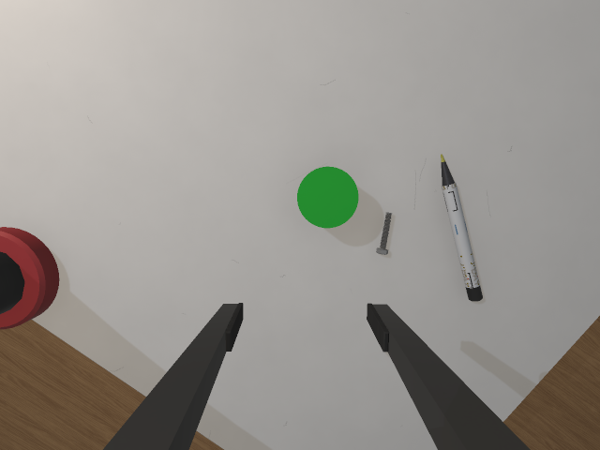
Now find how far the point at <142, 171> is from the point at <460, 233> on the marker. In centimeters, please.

28.5 centimetres.

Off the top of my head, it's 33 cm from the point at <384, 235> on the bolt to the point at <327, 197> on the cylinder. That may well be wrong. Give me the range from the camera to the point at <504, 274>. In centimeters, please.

31.2 centimetres.

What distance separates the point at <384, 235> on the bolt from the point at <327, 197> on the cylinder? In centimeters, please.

7.3 centimetres.

